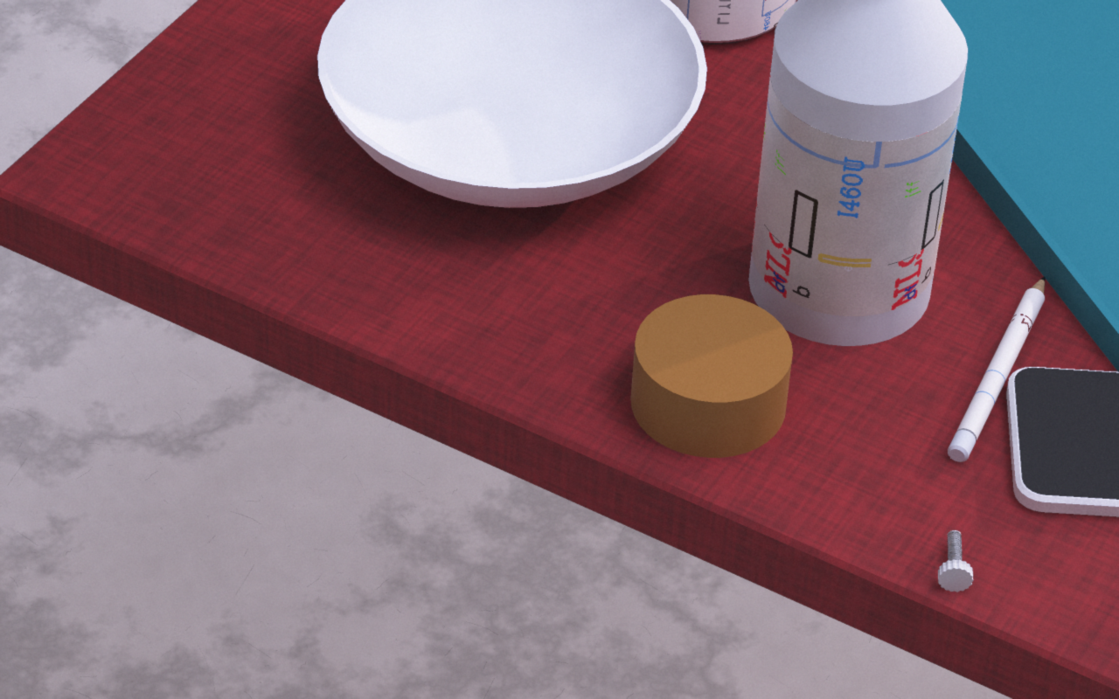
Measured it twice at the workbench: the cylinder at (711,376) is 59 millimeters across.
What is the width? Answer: 59 millimeters.
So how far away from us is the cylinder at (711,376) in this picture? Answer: 1269 millimeters.
